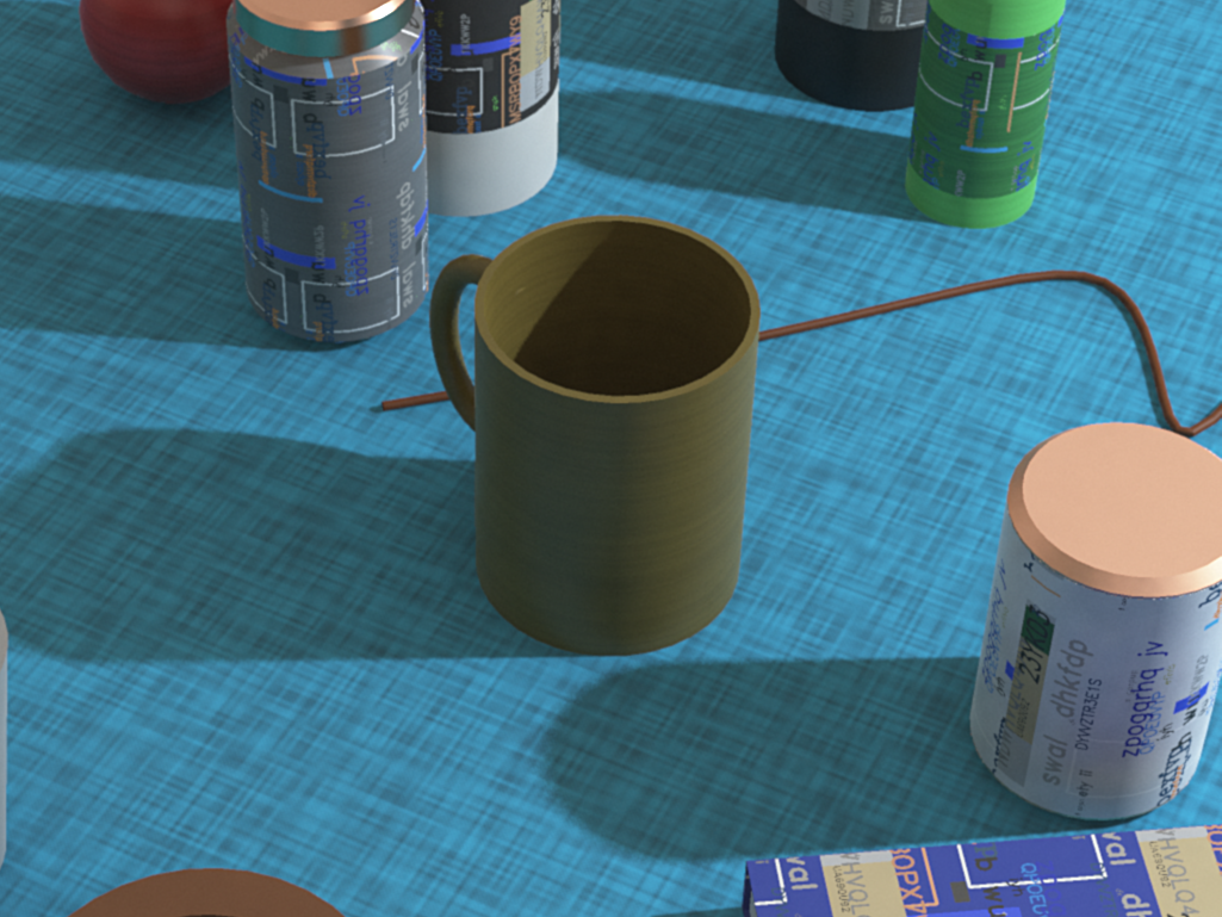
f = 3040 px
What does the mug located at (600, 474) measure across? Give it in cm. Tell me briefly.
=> The width of the mug located at (600, 474) is 9.2 centimeters.
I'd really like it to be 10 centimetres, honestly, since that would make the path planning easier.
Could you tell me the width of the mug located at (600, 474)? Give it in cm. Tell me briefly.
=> Edge to edge, the mug located at (600, 474) spans 9.2 centimeters.
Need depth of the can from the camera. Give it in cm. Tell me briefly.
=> The range from the camera to the can is 89.6 centimeters.
